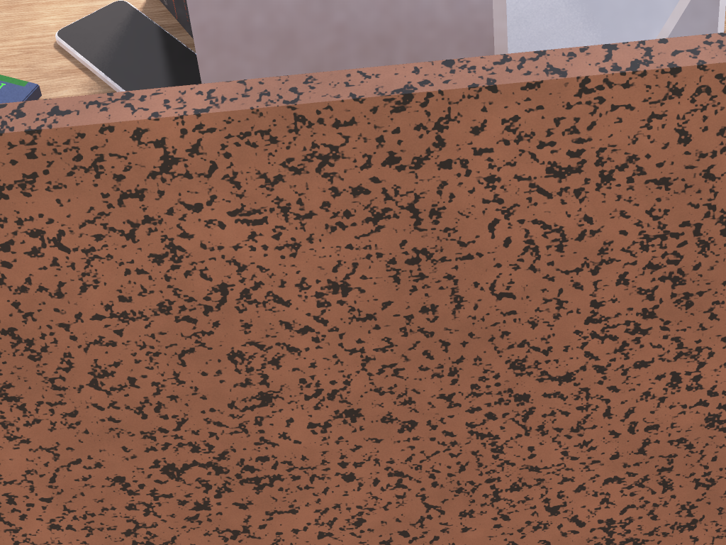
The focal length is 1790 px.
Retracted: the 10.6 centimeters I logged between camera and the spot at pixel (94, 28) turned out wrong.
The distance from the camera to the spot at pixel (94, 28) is 152.7 centimeters.
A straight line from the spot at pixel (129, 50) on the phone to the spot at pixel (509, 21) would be 50 centimeters long.
